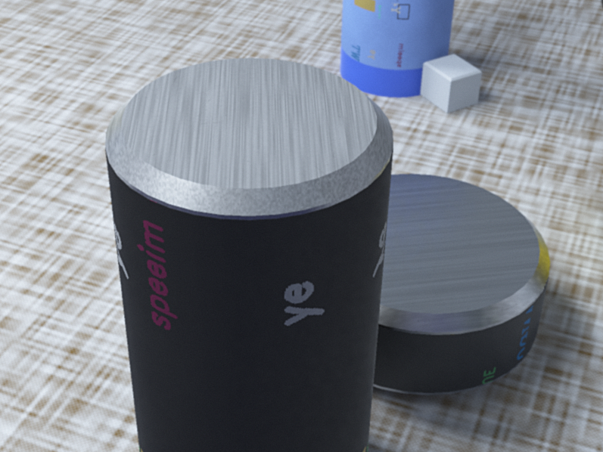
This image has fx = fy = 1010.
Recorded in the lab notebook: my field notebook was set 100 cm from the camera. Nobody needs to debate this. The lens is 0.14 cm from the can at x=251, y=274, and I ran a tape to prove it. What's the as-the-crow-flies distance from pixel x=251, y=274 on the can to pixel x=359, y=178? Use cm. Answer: 3.1 cm
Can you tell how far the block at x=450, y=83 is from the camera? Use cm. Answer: 46.5 cm
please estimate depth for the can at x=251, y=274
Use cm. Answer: 0.14 cm can't be right. It looks like about 21.6 cm.
